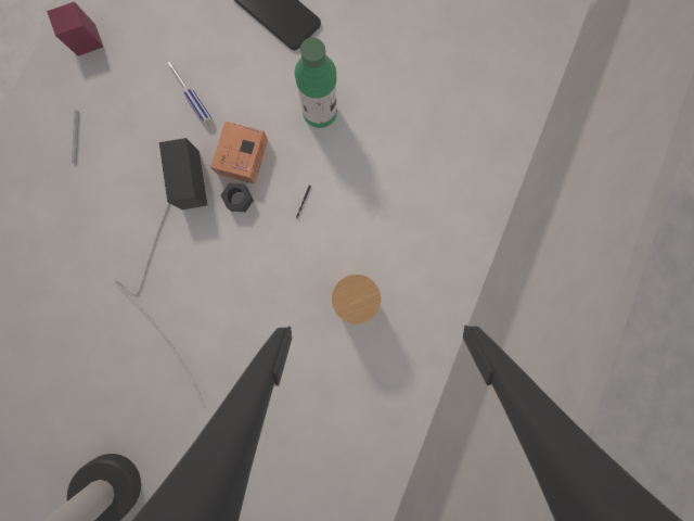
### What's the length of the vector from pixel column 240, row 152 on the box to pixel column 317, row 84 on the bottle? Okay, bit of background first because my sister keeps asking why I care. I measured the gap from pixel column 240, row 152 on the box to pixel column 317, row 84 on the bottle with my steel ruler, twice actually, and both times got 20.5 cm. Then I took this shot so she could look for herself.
20.5 cm

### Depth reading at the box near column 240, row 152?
65 cm

